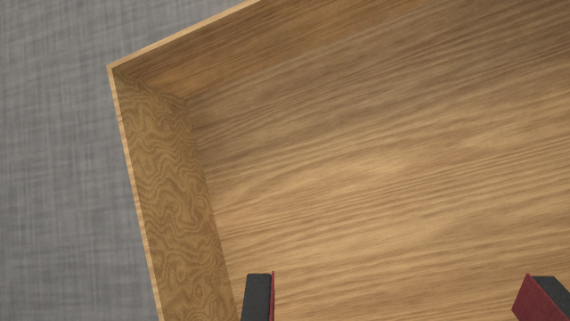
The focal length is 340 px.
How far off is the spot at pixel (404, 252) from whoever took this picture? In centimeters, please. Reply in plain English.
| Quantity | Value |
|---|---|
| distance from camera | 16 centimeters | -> The camera is 16 centimeters from the spot at pixel (404, 252).
